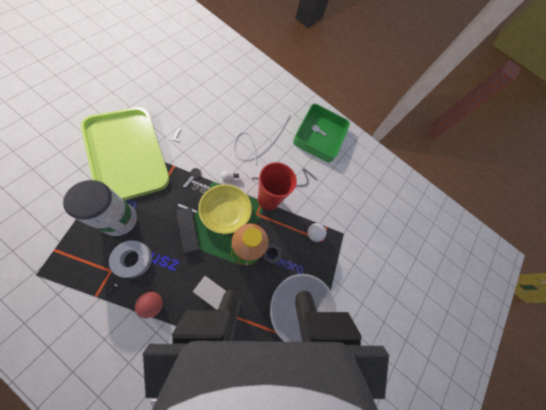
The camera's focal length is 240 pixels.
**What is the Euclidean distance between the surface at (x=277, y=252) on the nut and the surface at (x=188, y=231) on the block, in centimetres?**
18.7 centimeters

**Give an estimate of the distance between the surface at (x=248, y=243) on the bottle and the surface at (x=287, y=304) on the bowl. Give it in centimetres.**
18.4 centimeters

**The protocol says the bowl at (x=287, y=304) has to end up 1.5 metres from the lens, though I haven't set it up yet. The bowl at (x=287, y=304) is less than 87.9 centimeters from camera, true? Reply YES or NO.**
YES

